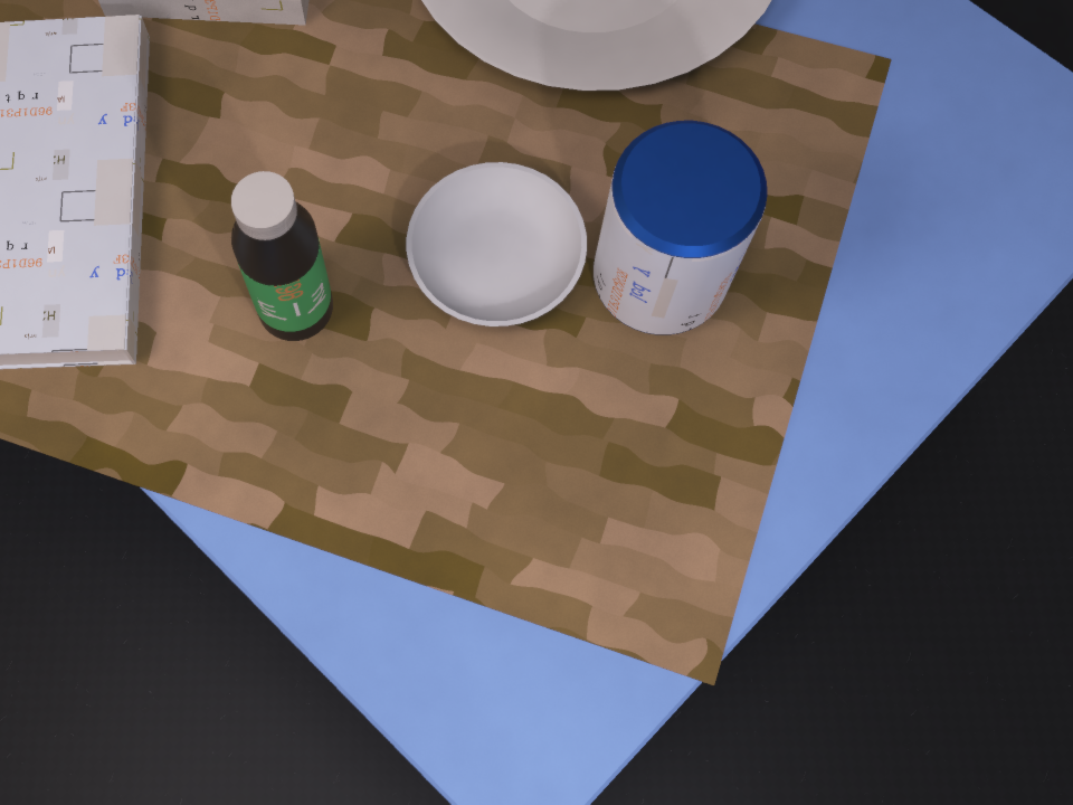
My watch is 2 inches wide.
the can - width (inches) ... 3
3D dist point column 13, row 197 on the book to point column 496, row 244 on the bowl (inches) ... 11
